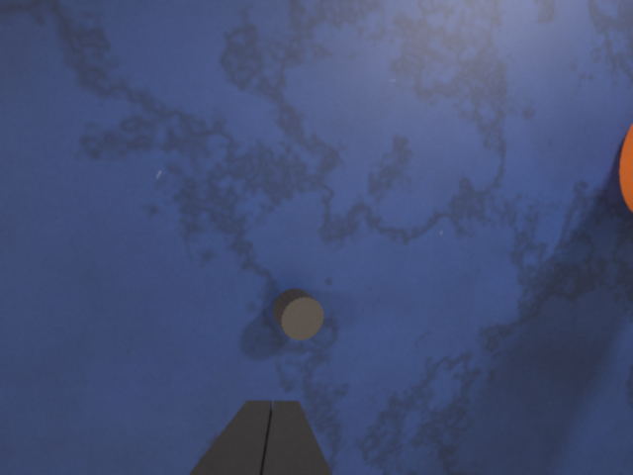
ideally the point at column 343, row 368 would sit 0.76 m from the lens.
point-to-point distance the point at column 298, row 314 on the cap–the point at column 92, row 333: 0.093 m
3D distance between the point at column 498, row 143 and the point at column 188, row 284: 0.196 m
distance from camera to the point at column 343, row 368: 0.231 m
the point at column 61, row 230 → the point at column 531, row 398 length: 0.312 m
